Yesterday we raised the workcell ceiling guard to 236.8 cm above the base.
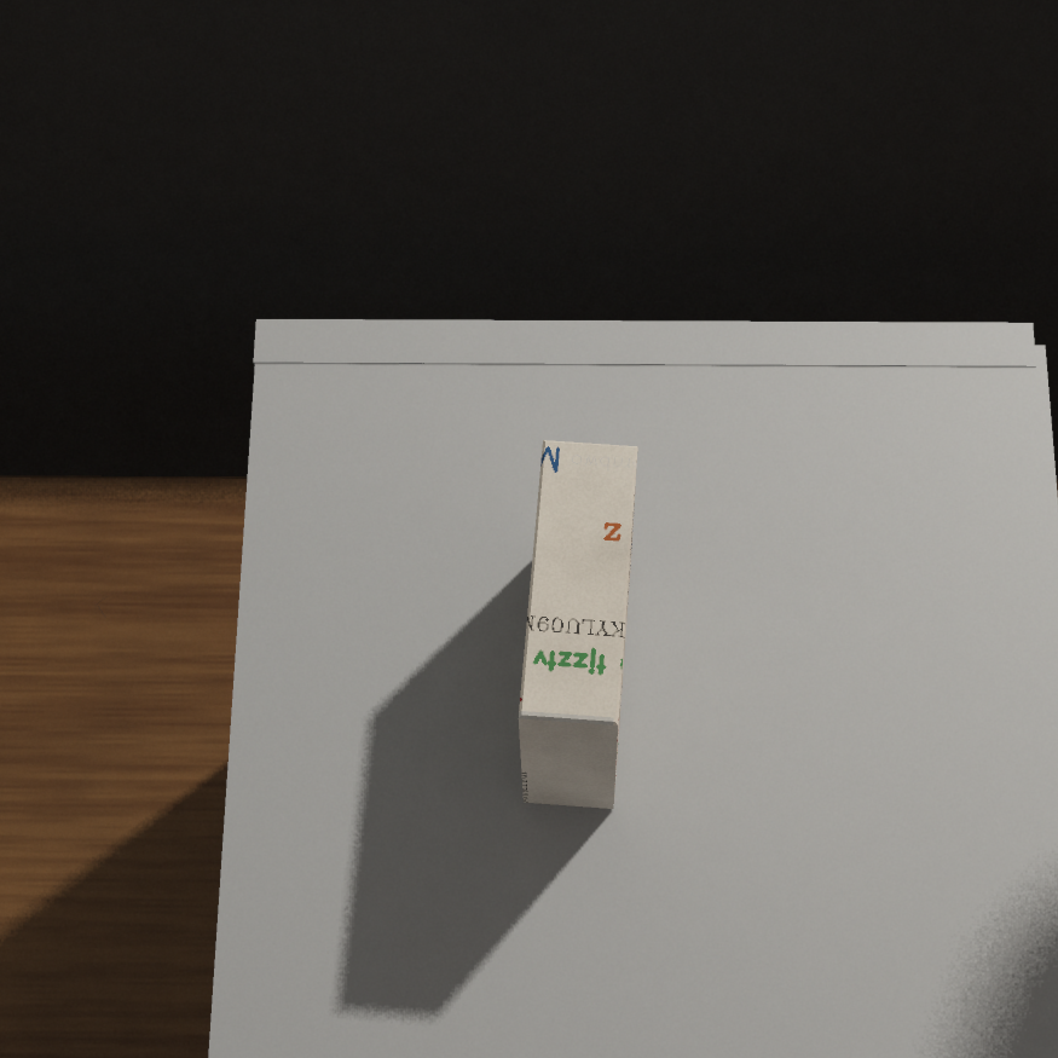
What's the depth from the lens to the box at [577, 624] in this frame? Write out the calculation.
Actual size ≈ 2.7 cm
Edges: (527, 620), (625, 627)
Apparent size = sqrt((625 - 527)^2 + (627 - 620)^2) = 98 px
Focal length ≈ 2410 px
Distance = focal length * actual size / apparent size = 2410 * 2.7 / 98 = 66.4 cm
